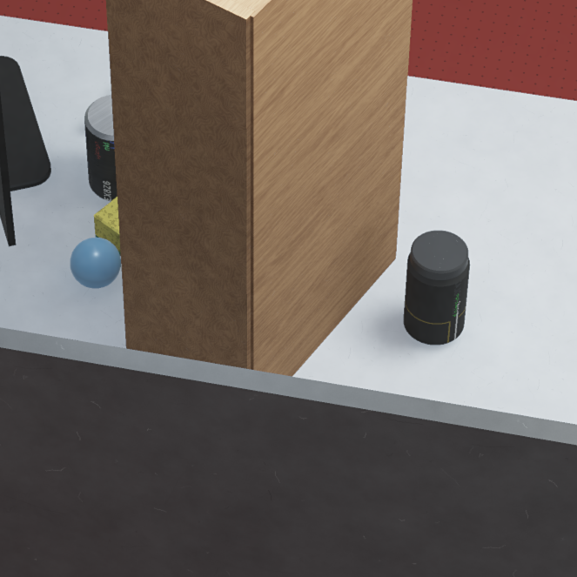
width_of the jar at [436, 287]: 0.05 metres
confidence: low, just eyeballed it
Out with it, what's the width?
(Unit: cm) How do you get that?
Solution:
Depth ≈ 262.2 cm
Edges: (406, 284), (467, 290)
Span in the image = √((467 − 406)² + (290 − 284)²) = 61 px
Focal length ≈ 2460 px
Physical span = depth × span in the image / focal length = 262.2 × 61 / 2460 = 6.5 cm
